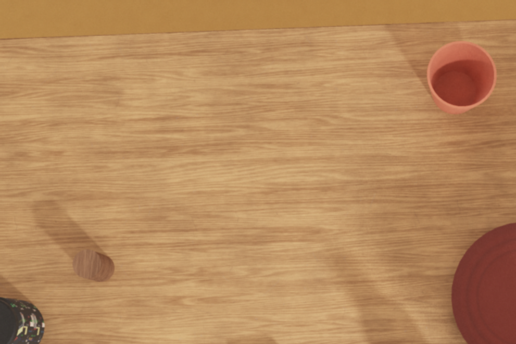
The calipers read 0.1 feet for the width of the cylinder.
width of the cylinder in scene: 0.1 feet
